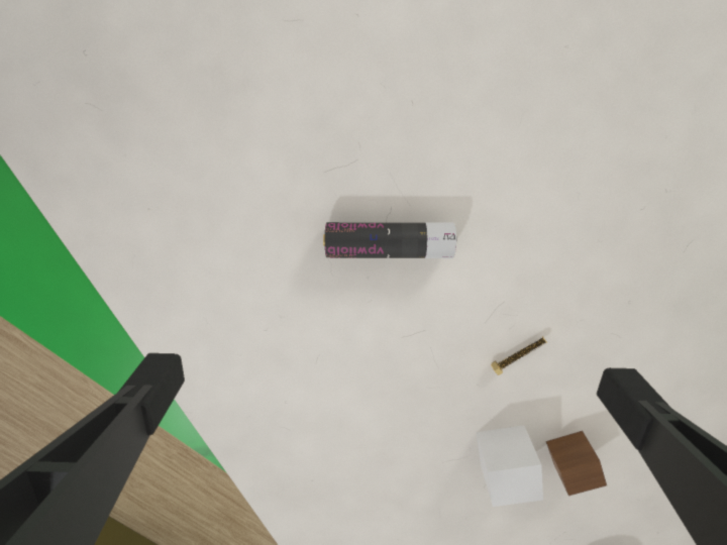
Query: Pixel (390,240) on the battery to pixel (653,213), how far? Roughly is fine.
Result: 0.14 m
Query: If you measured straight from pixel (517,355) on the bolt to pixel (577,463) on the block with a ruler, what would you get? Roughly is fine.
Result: 0.08 m
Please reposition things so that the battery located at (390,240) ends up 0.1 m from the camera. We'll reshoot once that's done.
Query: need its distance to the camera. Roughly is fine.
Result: 0.21 m
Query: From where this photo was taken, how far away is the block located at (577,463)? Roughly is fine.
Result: 0.27 m
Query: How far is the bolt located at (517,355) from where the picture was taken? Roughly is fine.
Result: 0.26 m
